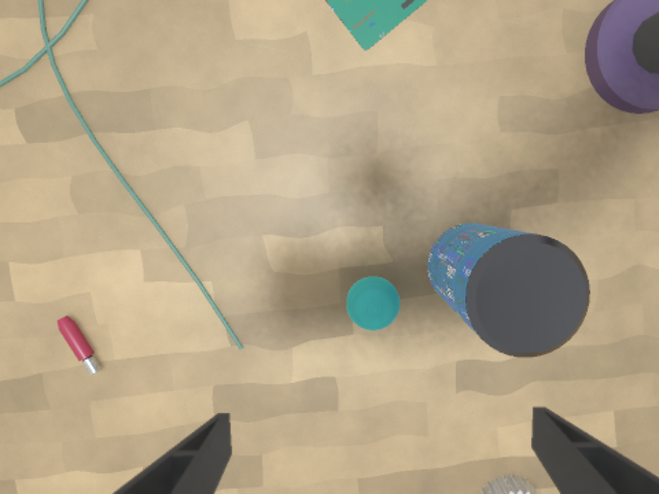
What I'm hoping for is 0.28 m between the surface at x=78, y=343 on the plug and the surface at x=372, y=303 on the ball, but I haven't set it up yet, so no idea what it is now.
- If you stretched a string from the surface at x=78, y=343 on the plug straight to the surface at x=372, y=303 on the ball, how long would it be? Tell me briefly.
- Close to 0.224 m.
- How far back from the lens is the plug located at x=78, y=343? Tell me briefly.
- About 0.355 m.
